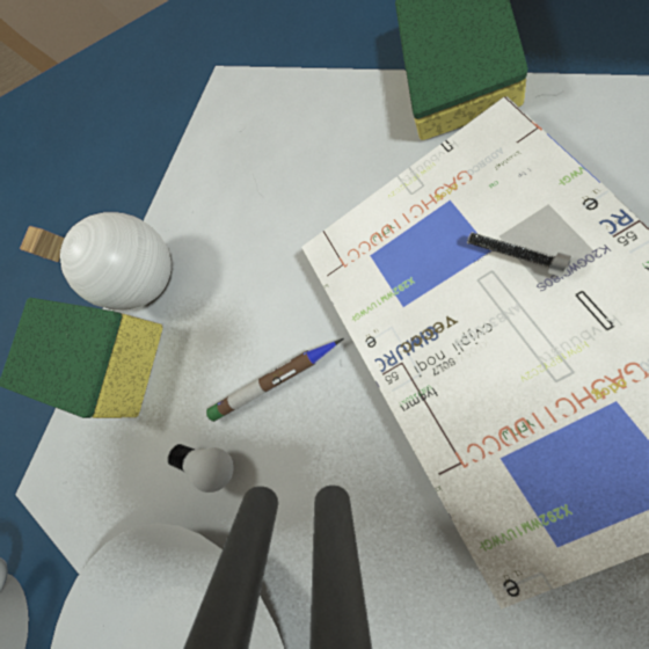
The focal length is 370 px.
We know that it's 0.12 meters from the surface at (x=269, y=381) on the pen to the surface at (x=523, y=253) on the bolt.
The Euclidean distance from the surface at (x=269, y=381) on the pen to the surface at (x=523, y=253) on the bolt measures 0.12 meters.
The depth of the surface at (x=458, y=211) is 0.15 meters.
